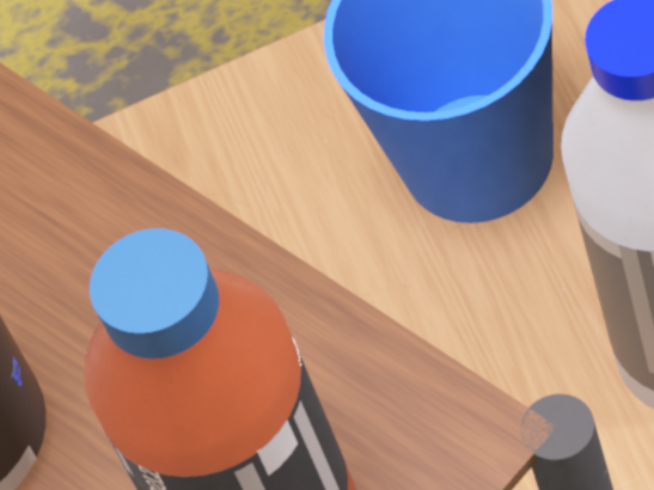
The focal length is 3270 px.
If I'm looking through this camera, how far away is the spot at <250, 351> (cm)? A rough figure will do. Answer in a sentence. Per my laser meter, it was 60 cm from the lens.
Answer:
The distance between the lens and the spot at <250, 351> is 60 cm.
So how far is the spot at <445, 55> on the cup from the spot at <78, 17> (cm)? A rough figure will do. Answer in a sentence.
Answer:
From the spot at <445, 55> on the cup to the spot at <78, 17> it is 26 cm.
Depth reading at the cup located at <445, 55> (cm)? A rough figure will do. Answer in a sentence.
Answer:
The z-distance from the camera to the cup located at <445, 55> is 86 cm.
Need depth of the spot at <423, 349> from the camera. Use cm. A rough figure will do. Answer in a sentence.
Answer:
In camera coordinates, the spot at <423, 349> has a depth of 68 cm.
